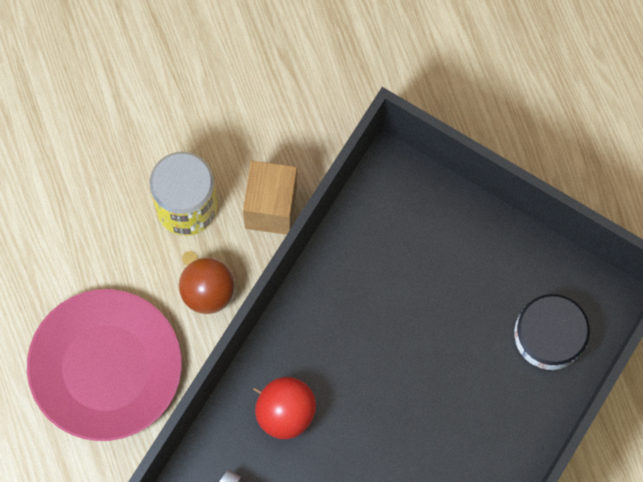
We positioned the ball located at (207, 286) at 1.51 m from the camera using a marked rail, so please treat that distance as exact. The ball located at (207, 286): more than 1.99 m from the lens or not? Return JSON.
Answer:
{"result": false}
